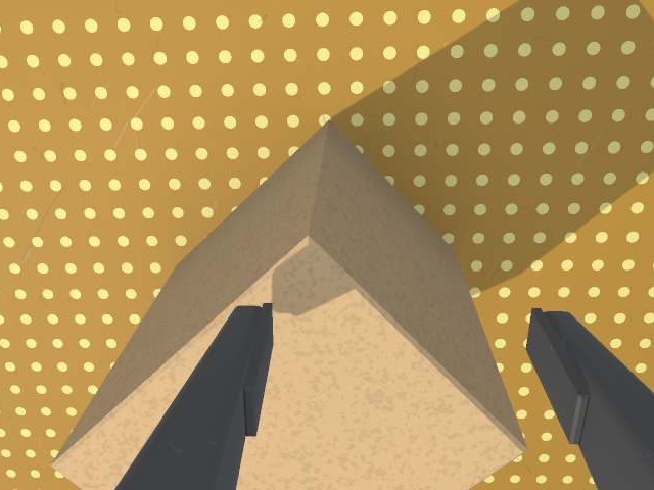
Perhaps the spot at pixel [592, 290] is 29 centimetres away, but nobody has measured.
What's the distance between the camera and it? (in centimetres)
About 21.8 cm.
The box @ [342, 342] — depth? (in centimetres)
About 11.4 cm.
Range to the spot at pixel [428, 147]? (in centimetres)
About 20.2 cm.
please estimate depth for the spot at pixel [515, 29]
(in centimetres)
About 18.9 cm.
